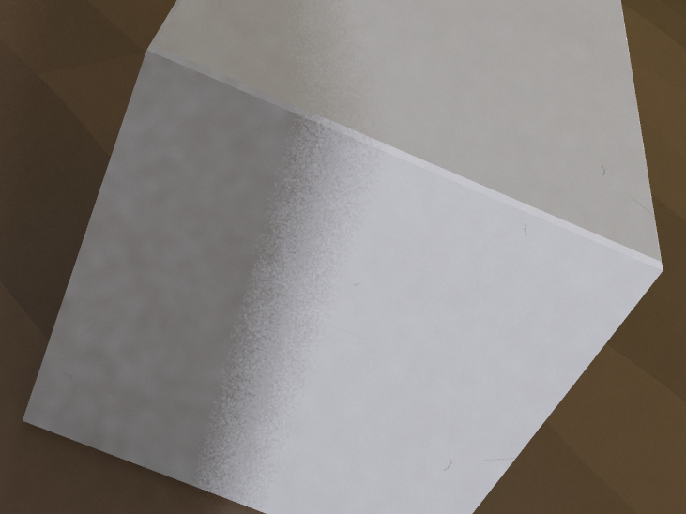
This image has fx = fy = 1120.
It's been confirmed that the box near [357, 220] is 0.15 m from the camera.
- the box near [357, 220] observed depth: 0.15 m
